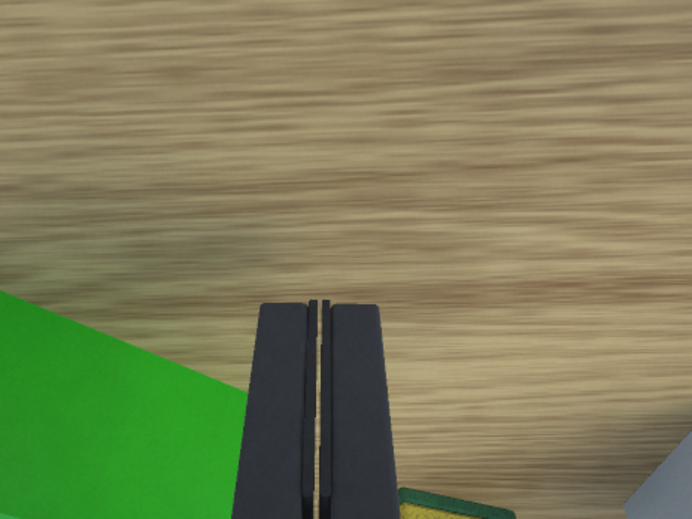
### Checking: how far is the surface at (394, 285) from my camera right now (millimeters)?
154 millimeters

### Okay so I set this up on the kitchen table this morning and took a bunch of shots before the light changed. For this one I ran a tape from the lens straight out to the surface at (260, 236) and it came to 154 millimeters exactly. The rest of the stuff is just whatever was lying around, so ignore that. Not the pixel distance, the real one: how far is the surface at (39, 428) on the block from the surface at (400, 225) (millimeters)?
113 millimeters

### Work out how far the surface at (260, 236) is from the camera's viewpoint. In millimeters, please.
154 millimeters

